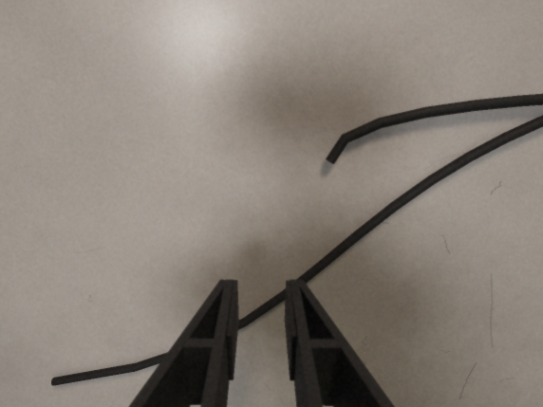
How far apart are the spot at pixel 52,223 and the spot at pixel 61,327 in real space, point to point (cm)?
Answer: 5.5
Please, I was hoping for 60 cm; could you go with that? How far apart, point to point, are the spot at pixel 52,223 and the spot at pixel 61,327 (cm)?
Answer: 5.5
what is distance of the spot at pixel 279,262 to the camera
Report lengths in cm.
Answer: 13.8
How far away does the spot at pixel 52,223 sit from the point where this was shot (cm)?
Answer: 12.7
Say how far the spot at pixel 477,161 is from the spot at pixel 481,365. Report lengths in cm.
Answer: 10.8
